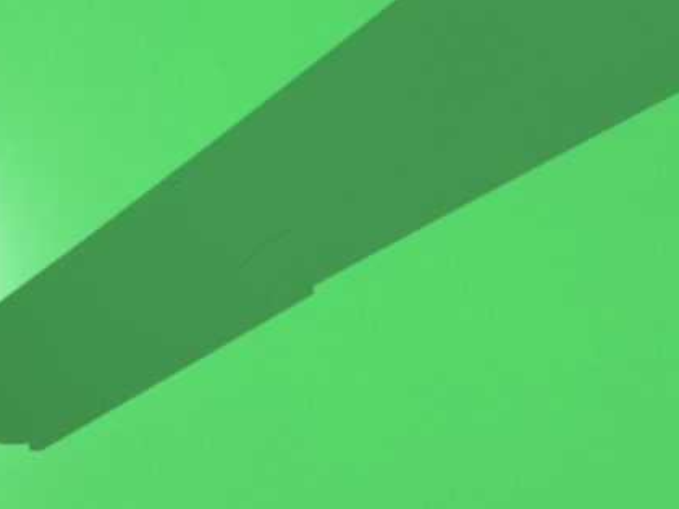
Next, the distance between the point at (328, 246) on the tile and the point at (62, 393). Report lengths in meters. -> 0.033 metres
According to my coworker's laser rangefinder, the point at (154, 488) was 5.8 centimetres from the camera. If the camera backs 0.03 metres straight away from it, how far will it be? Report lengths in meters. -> 0.088 metres
